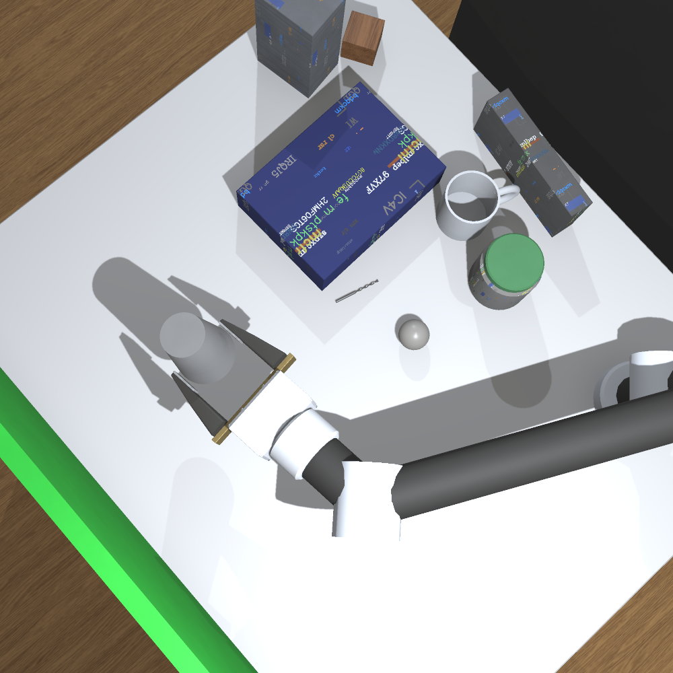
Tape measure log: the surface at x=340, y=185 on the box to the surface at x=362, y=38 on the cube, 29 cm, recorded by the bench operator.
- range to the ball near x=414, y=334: 167.2 cm
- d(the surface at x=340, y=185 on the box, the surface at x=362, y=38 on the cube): 29 cm
